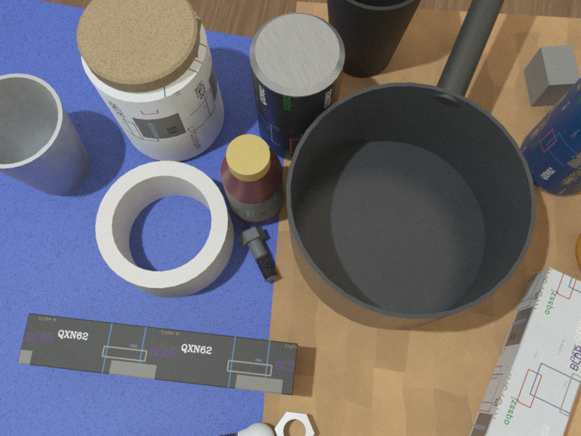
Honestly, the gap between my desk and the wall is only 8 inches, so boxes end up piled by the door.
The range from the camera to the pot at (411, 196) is 19 inches.
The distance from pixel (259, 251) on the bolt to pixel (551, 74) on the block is 11 inches.
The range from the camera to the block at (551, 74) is 19 inches.
